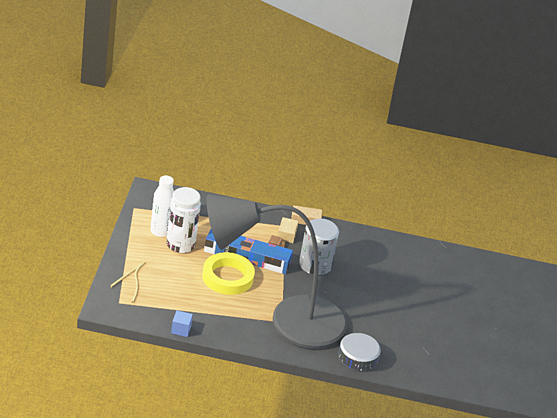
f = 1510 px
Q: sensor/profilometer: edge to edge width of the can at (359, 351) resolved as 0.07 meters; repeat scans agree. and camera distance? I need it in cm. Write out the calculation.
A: Real span = 7.0 cm (given)
Endpoints: (340, 347), (379, 356)
Span in pixels = sqrt((379 - 340)^2 + (356 - 347)^2) = 40 px
Distance = focal length * real span / span in pixels = 1510 * 7.0 / 40 = 264.2 cm
